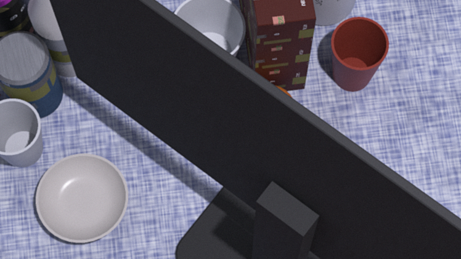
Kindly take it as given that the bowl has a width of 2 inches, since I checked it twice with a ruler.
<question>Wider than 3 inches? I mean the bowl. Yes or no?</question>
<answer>no</answer>
